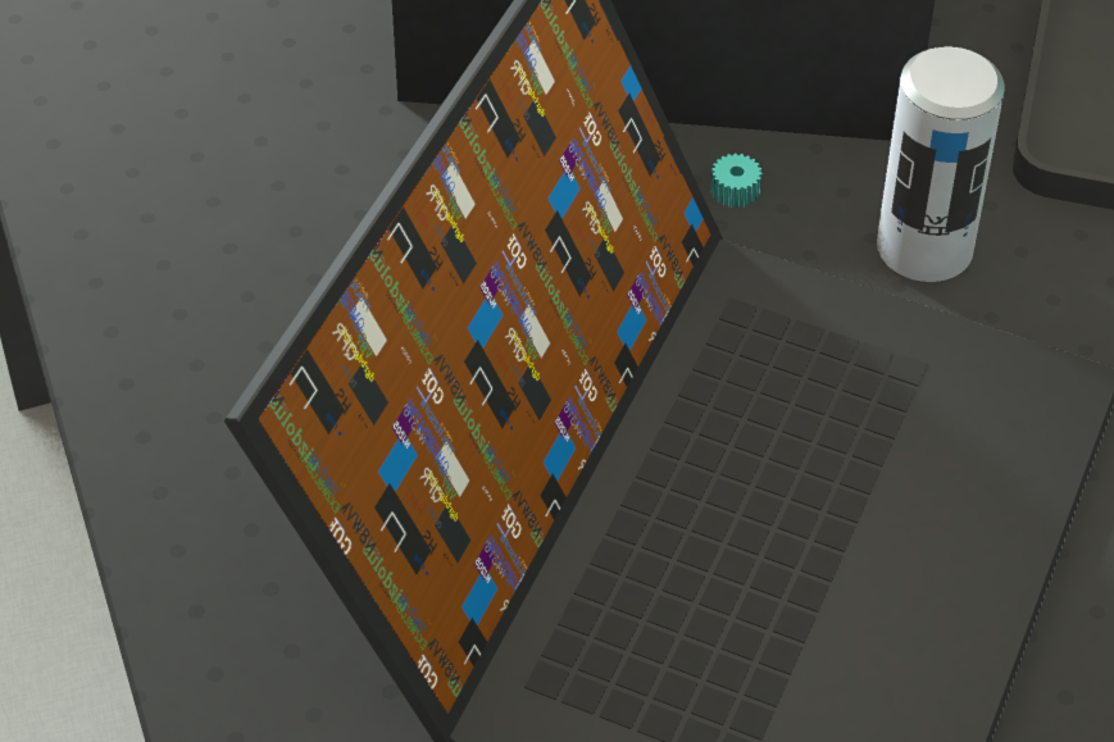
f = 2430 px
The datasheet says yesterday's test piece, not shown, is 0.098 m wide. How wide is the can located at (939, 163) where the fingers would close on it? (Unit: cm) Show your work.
Distance from the camera: about 127.2 cm
Endpoints: (889, 157), (987, 172)
Apparent size = sqrt((987 - 889)^2 + (172 - 157)^2) = 99 px
Real size = distance from the camera * apparent size / focal length = 127.2 * 99 / 2430 = 5.2 cm
